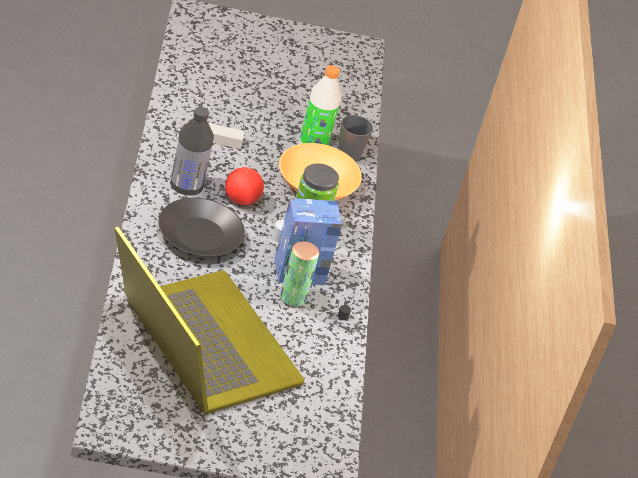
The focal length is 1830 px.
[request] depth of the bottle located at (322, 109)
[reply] 3.89 metres
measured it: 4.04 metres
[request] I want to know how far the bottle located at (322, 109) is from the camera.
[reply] 4.04 metres
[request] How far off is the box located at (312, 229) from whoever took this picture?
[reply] 3.69 metres
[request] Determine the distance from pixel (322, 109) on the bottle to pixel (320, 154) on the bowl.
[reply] 0.11 metres
